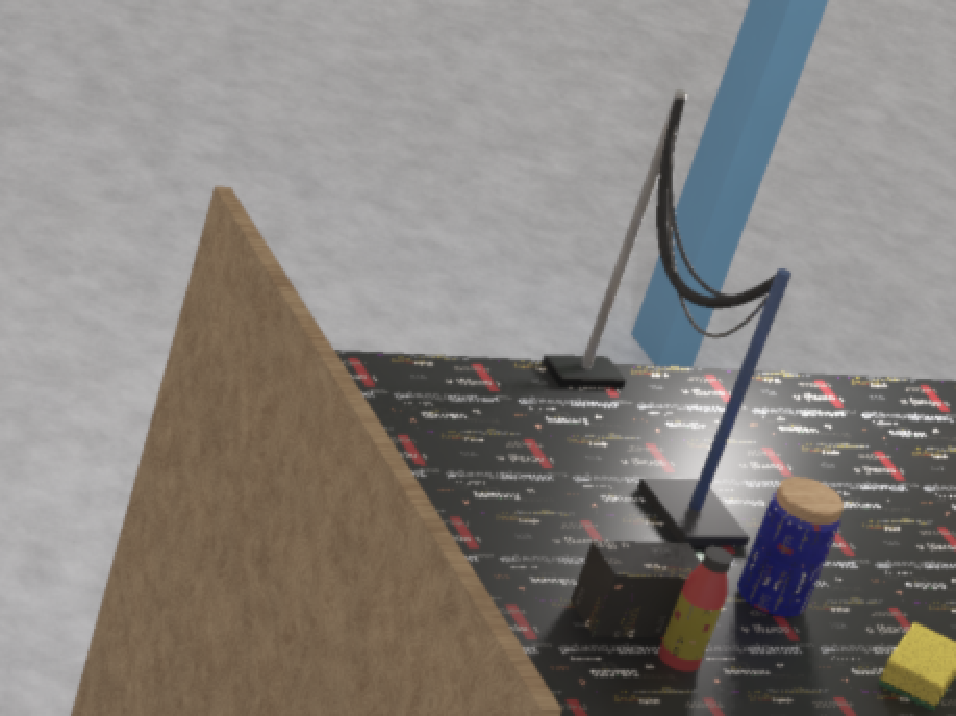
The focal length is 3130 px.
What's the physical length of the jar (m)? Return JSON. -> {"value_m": 0.15}
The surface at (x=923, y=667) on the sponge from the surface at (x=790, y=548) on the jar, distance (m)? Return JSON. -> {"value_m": 0.19}
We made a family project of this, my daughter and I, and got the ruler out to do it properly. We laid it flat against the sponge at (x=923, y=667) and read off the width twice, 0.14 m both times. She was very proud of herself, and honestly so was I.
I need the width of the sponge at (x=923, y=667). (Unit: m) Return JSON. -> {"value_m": 0.14}
